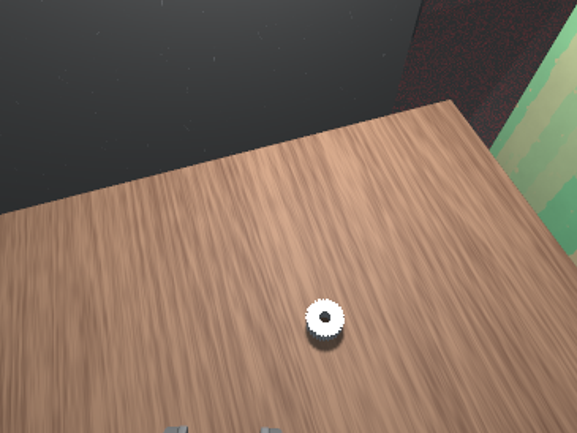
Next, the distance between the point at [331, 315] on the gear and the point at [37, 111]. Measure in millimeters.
489 mm.

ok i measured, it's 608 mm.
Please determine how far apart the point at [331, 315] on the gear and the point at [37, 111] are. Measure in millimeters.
608 mm.

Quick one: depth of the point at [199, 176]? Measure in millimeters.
660 mm.

